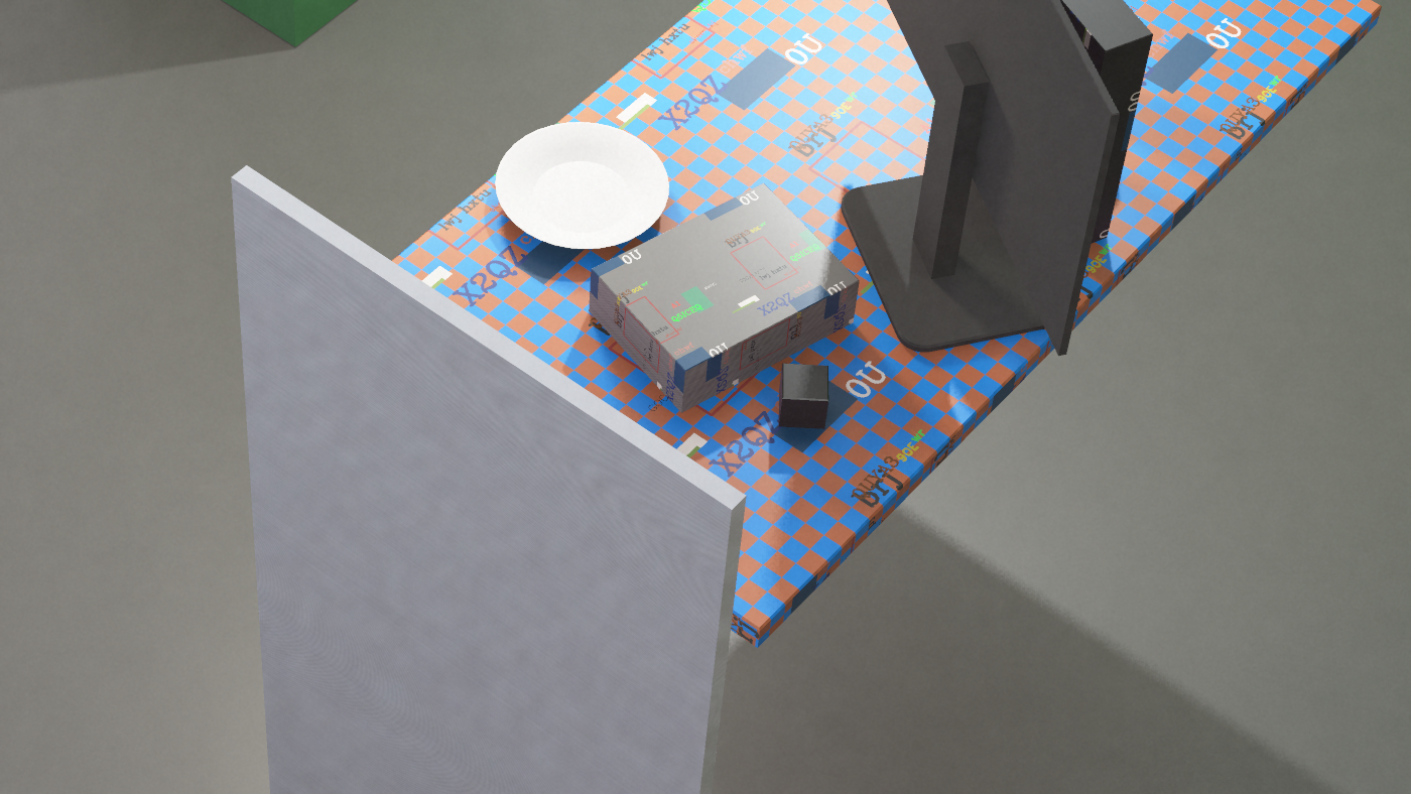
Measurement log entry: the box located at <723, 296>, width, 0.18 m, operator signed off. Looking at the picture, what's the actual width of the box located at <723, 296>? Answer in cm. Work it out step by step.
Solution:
True span = 18.0 cm (given)
Answer: 18.0 cm
